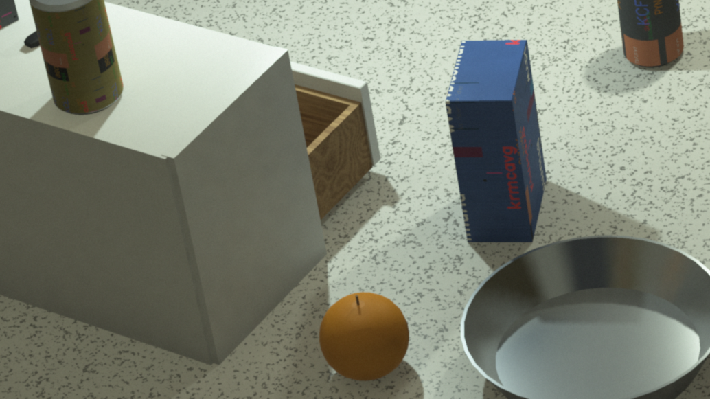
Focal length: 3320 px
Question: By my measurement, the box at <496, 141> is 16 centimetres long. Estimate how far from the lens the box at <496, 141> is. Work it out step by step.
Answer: Actual span ≈ 16.0 cm (given)
Endpoints: (481, 40), (510, 242)
Span in pixels = √((510 − 481)² + (242 − 40)²) = 204 px
Distance = focal length × actual span ÷ span in pixels = 3320 × 16.0 ÷ 204 = 260.4 cm
